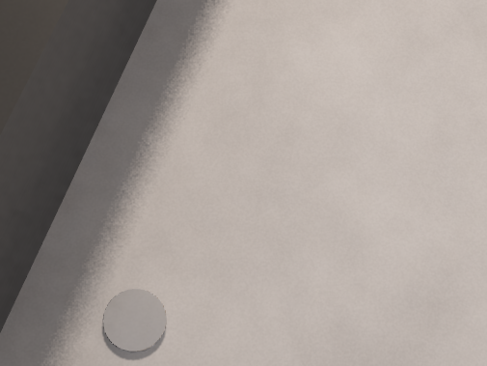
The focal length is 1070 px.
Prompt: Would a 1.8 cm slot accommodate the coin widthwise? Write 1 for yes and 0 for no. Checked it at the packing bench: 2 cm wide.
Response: 0

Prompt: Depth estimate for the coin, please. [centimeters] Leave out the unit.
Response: 34.2

